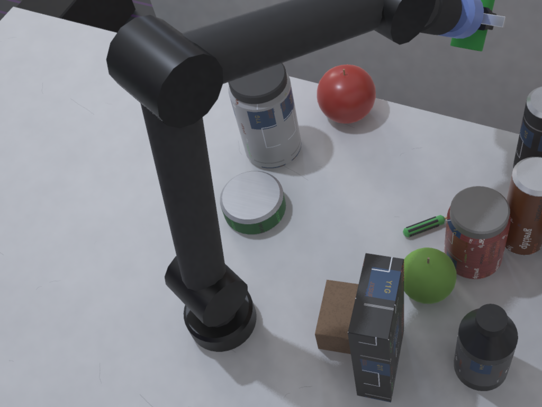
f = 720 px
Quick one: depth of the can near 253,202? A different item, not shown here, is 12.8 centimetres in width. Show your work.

Actual size ≈ 8.3 cm
Edge pixels: (222, 211), (283, 194)
Apparent size = √((283 - 222)² + (211 - 194)²) = 63 px
Distance from the camera = focal length · actual size / apparent size = 720 · 8.3 / 63 = 94.9 cm
